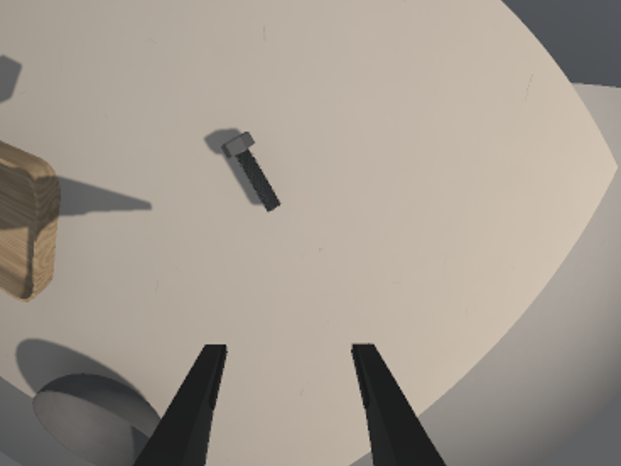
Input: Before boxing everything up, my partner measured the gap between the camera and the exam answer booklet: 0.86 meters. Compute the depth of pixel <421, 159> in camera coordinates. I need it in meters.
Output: Approximately 0.225 meters.
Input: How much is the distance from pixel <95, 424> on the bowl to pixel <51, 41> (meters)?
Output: Approximately 0.451 meters.
